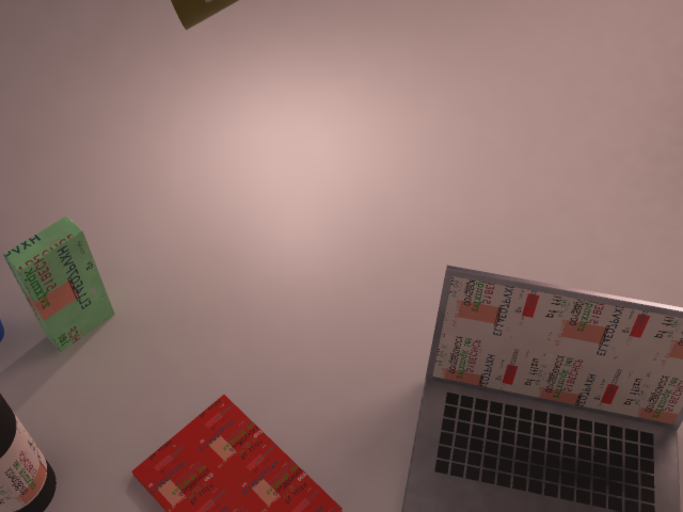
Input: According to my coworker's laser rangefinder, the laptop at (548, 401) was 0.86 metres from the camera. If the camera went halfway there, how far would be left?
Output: 0.43 metres.
